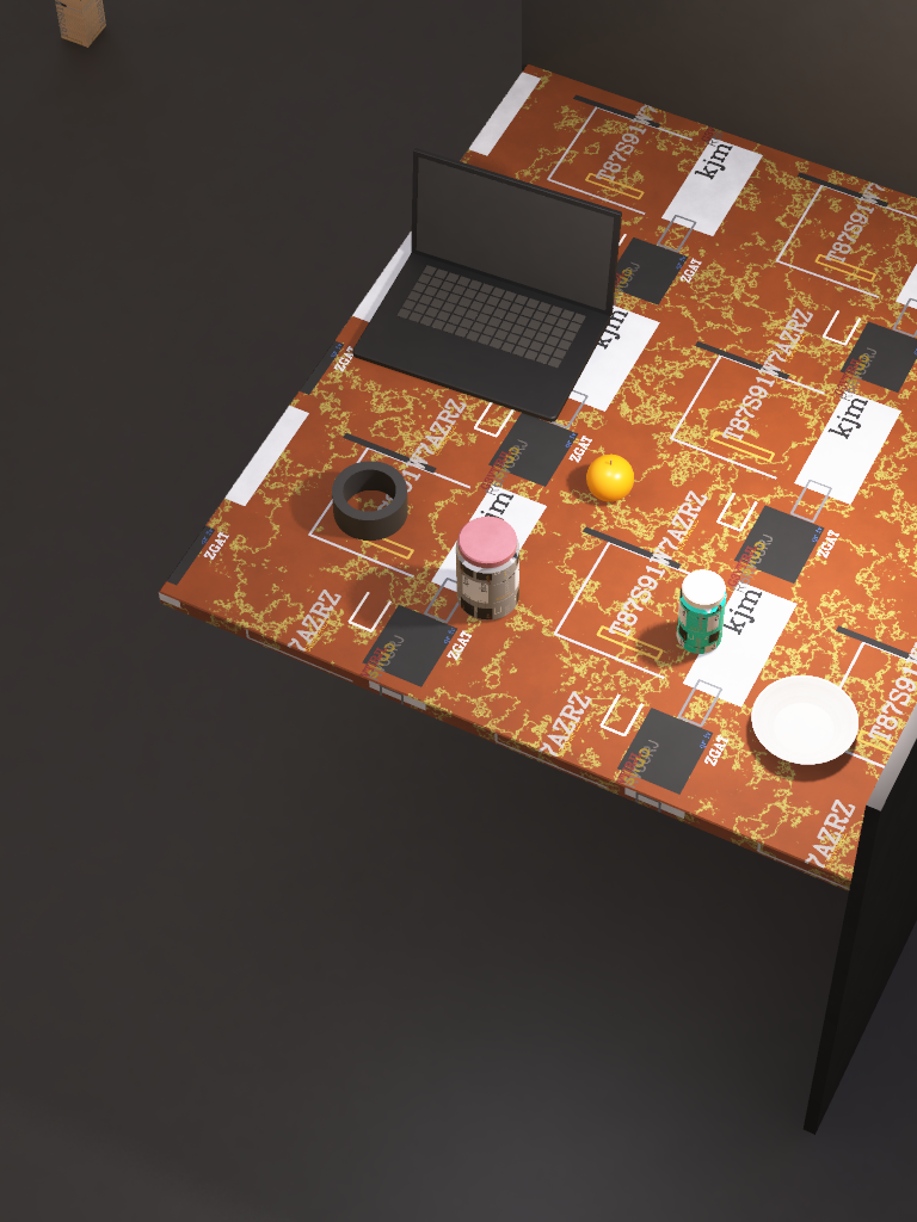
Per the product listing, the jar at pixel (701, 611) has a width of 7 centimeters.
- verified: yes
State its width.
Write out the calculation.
Physical span = 7.0 cm (given)
There's nothing to calculate: the width is 7.0 cm.
